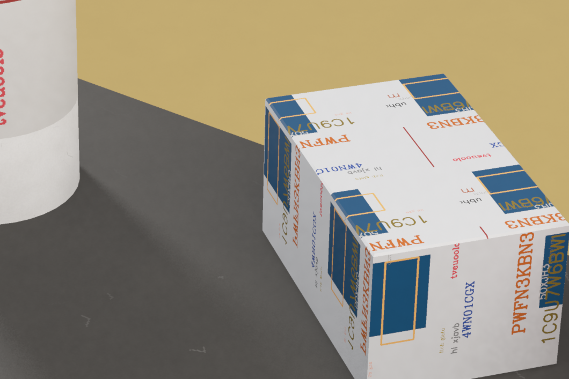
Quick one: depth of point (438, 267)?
85.3cm
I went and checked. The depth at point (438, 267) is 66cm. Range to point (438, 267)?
66cm
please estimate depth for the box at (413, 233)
66.1cm
